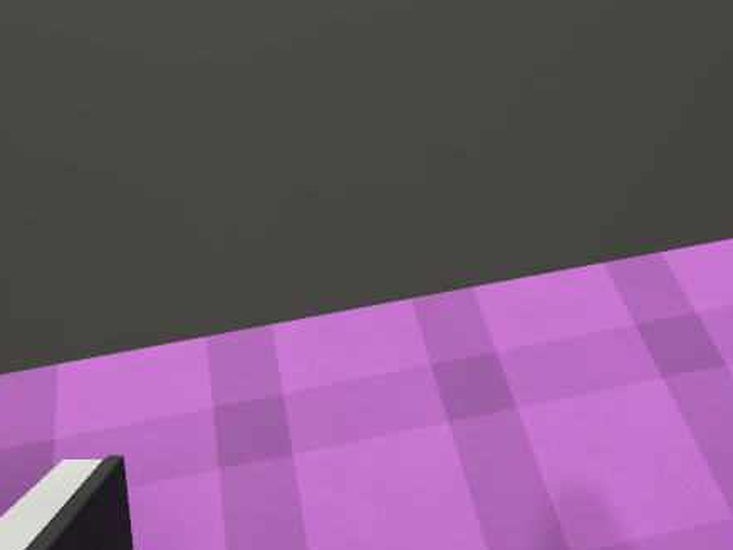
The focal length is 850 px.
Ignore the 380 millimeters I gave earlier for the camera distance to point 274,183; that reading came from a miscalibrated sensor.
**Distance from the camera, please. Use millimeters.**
Depth: 221 millimeters.

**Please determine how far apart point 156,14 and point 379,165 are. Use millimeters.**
~103 millimeters

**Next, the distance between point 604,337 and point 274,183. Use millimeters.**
Somewhere around 93 millimeters.

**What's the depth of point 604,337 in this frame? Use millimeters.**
Approximately 181 millimeters.

